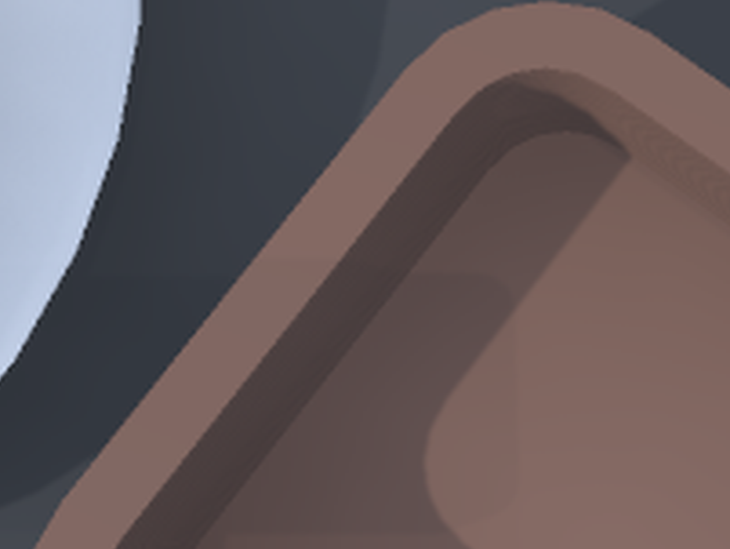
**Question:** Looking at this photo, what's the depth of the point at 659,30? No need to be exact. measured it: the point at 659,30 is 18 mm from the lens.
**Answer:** It looks closer to 18 cm, so I'd double-check that 18 mm.

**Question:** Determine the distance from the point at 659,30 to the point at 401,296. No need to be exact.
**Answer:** approx. 5 cm

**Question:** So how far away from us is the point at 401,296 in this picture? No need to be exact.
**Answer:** approx. 18 cm

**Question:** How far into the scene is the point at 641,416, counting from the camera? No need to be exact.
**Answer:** approx. 17 cm

